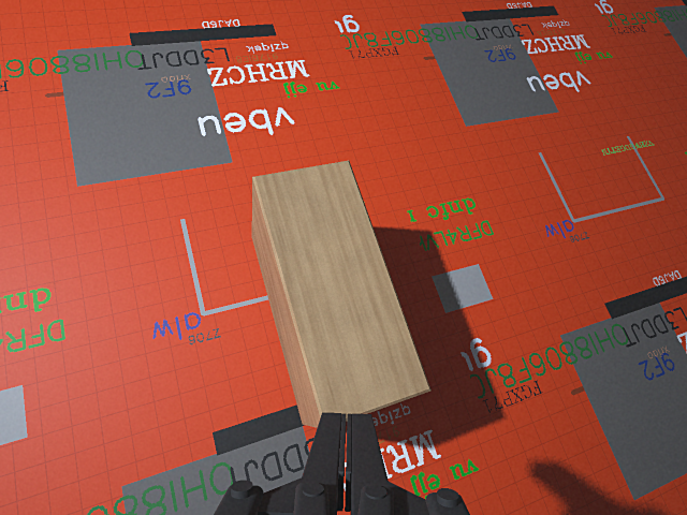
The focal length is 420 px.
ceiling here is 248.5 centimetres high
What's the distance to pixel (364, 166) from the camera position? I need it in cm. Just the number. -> 39.7
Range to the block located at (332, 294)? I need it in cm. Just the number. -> 24.3
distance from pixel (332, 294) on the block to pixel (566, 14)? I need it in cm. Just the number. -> 52.4
